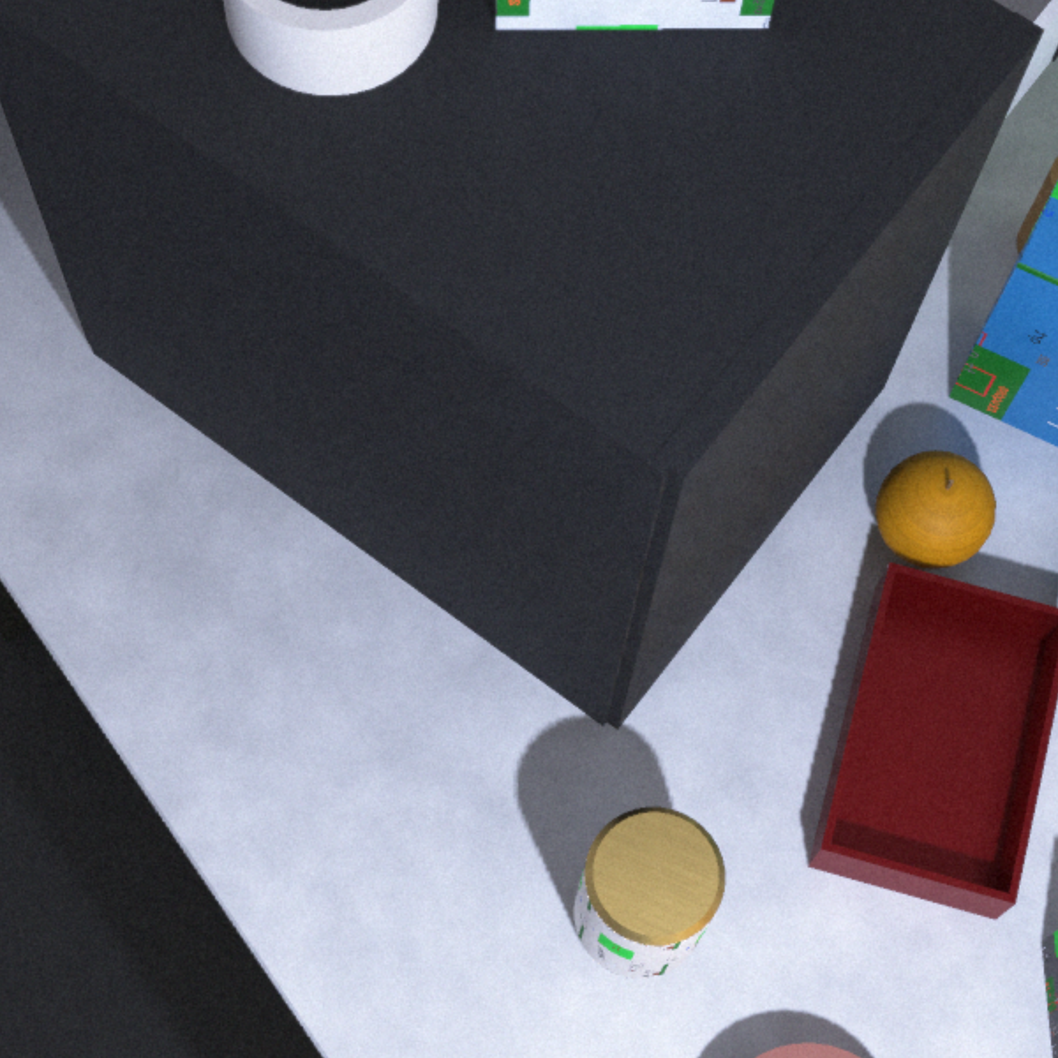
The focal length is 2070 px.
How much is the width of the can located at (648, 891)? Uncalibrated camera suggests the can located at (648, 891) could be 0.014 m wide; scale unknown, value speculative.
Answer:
Approx. 0.071 m
